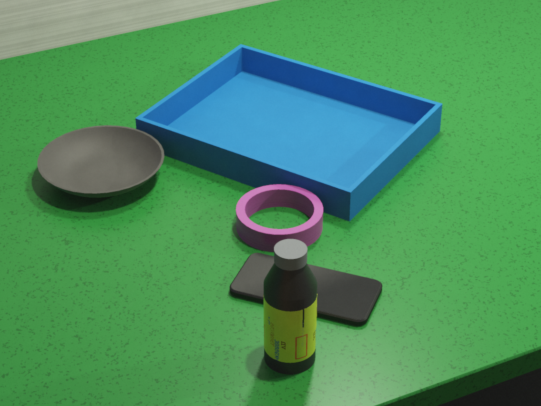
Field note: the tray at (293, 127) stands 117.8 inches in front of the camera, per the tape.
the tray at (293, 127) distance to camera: 117.8 inches
